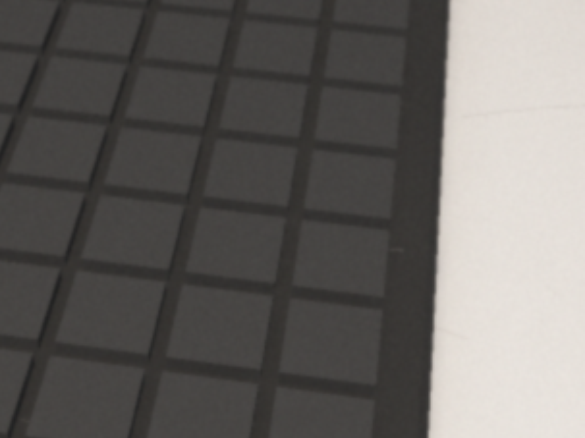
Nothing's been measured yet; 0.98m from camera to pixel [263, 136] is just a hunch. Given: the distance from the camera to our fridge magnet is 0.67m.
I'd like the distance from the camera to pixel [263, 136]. 0.247m
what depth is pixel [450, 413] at 0.224m
